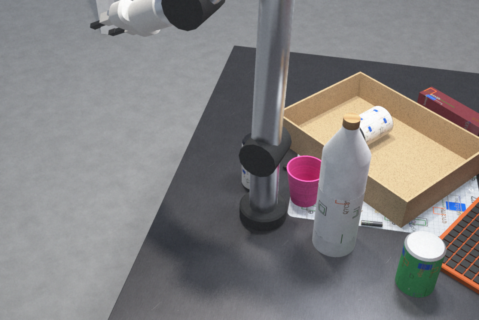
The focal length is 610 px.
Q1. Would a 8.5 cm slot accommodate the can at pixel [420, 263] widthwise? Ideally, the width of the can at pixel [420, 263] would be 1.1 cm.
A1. Yes

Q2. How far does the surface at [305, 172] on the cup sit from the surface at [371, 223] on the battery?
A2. 18.3 cm

